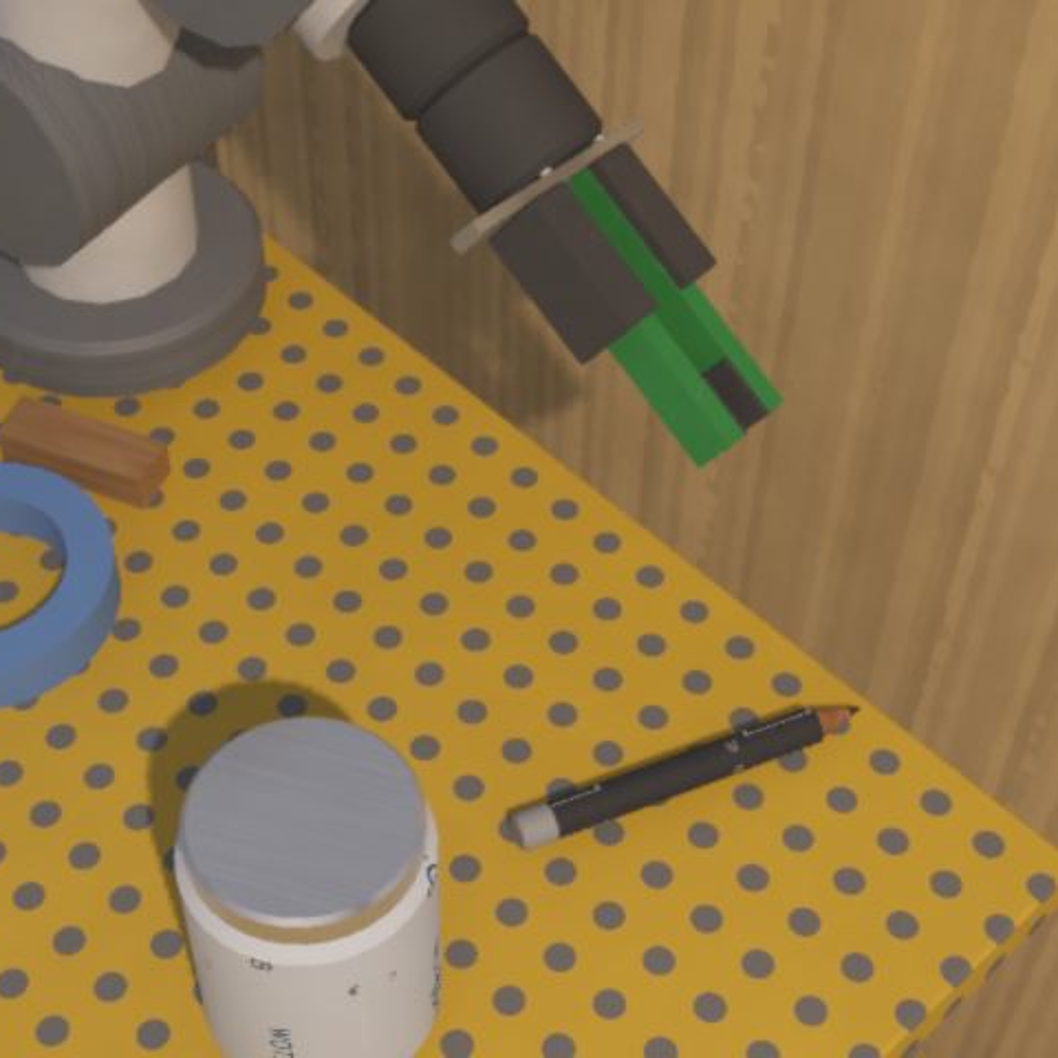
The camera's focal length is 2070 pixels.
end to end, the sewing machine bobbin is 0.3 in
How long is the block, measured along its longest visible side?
3 in

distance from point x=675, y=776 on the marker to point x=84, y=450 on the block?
11.7 in

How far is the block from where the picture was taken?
35.4 in

